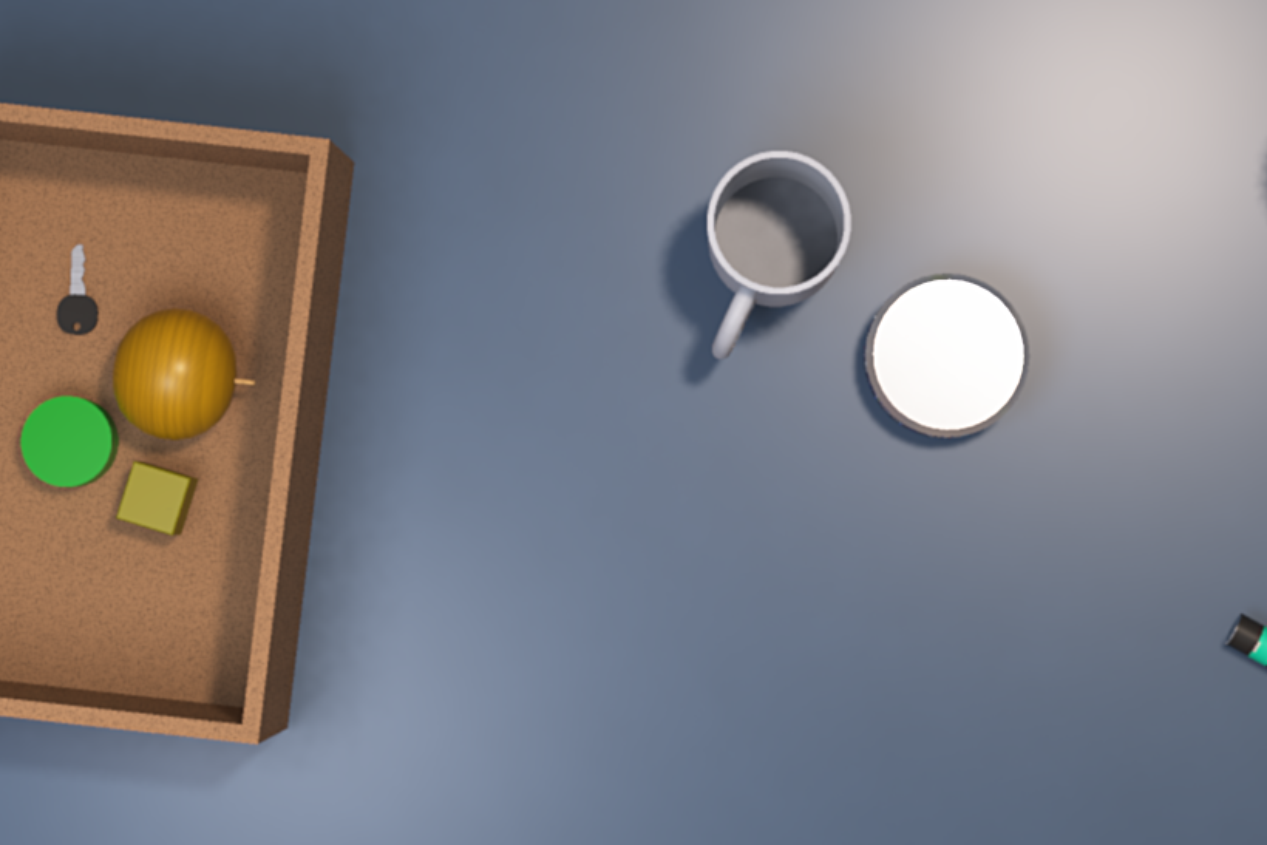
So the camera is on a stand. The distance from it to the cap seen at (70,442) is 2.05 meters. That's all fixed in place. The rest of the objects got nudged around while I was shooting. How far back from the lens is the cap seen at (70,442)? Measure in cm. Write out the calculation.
Distance ≈ 205.0 cm, as given
So the depth is 205.0 cm.
